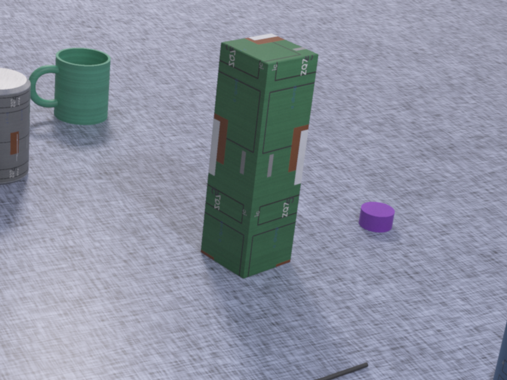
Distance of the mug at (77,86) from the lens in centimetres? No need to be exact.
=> 145 cm
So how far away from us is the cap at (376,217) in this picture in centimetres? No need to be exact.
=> 131 cm
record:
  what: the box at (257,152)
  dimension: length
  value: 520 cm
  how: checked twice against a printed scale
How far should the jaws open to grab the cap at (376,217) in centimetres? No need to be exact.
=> 4 cm
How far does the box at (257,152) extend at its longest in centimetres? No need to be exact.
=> About 24 cm, going by the photo. Is 520 cm a typo?
